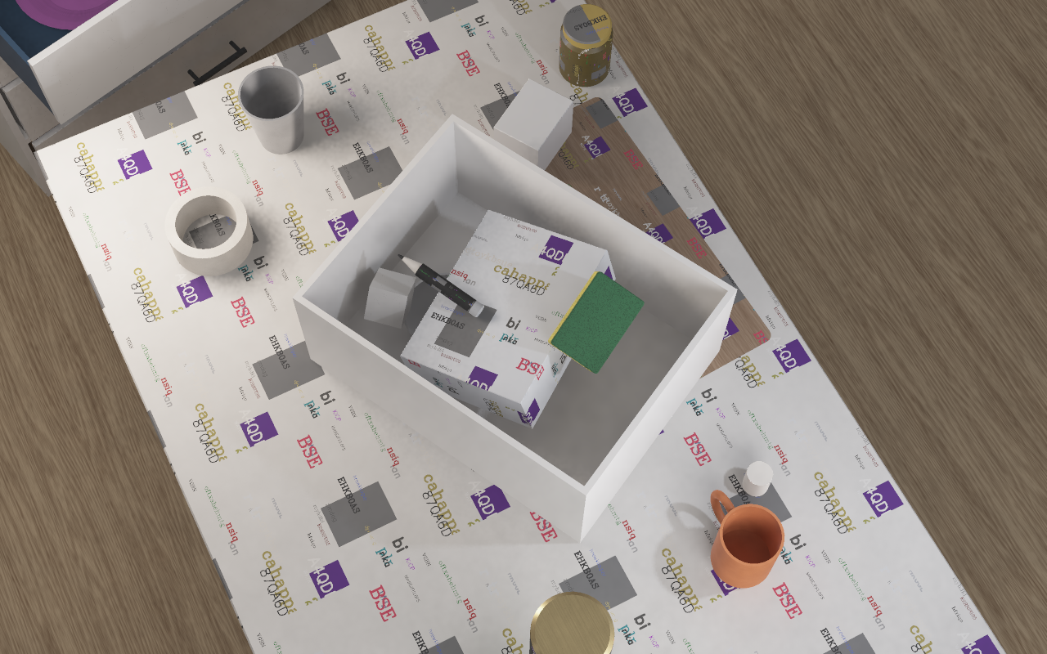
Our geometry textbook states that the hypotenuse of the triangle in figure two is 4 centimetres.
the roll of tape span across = 10 centimetres
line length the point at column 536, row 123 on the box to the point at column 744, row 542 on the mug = 58 centimetres
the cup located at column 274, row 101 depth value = 199 centimetres
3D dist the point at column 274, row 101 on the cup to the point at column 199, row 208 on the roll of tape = 17 centimetres
